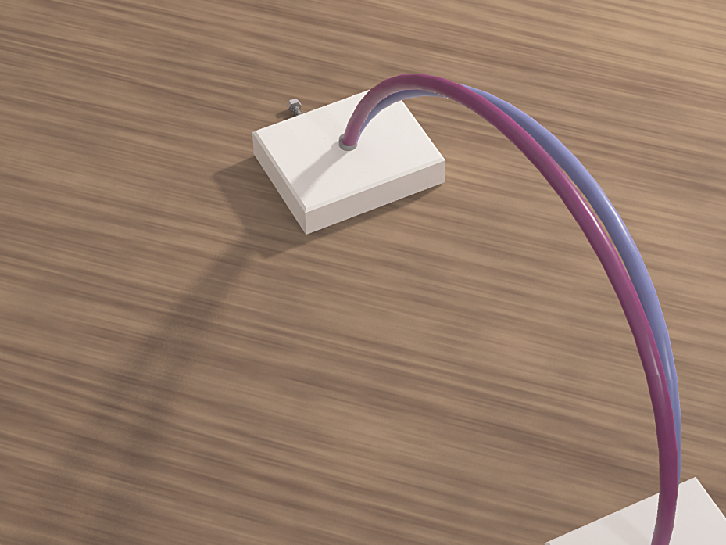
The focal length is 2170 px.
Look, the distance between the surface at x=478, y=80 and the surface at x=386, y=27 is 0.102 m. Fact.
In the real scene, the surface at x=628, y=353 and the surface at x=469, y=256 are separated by 0.154 m, point to point.
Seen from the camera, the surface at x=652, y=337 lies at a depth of 1.344 m.
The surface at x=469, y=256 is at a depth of 1.716 m.
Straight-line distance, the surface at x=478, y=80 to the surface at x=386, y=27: 0.102 m.
